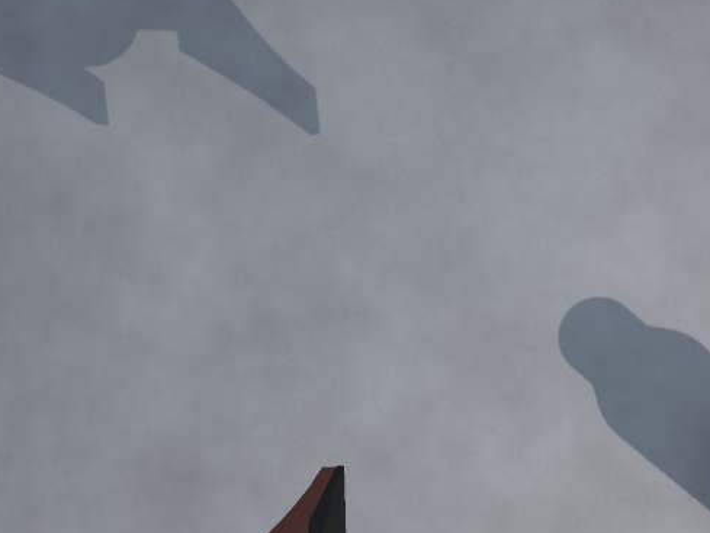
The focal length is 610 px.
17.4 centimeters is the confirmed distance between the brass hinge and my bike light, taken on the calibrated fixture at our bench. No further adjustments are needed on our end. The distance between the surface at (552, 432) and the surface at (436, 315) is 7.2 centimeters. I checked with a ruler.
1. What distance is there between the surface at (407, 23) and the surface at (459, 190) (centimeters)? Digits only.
7.8
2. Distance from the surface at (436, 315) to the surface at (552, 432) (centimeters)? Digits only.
7.2
